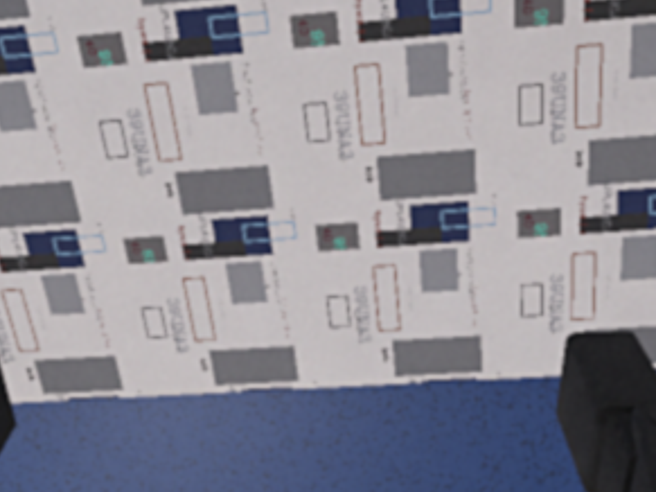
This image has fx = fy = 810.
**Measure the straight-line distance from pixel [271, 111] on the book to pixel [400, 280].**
The distance from pixel [271, 111] on the book to pixel [400, 280] is 5.6 cm.

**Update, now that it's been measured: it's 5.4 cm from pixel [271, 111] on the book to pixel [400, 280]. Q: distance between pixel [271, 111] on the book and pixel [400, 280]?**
Taking depth into account, pixel [271, 111] on the book and pixel [400, 280] are 5.4 cm apart.

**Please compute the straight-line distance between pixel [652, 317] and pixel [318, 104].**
A string stretched from pixel [652, 317] to pixel [318, 104] would measure 10.2 cm.

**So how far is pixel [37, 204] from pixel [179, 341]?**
Pixel [37, 204] and pixel [179, 341] are 5.1 cm apart.

